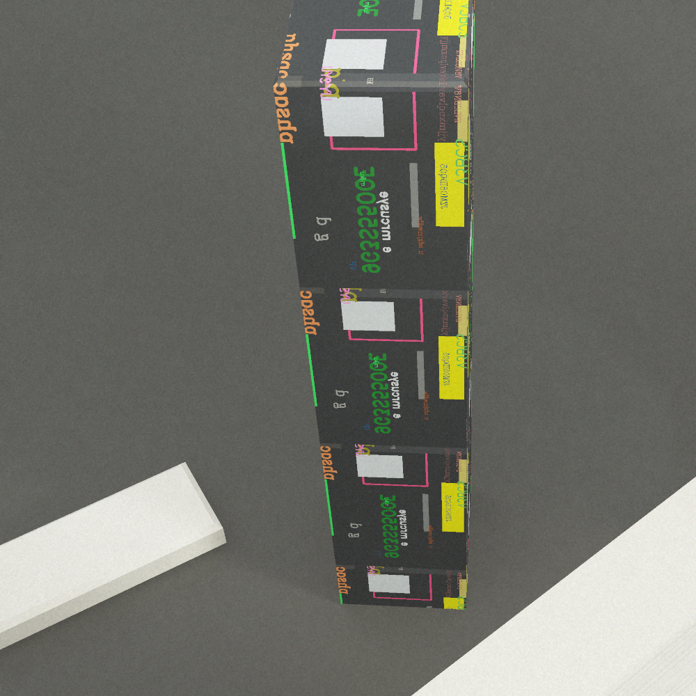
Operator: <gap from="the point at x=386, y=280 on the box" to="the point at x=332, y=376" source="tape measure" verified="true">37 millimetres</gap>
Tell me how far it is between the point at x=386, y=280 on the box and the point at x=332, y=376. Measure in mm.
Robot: 37
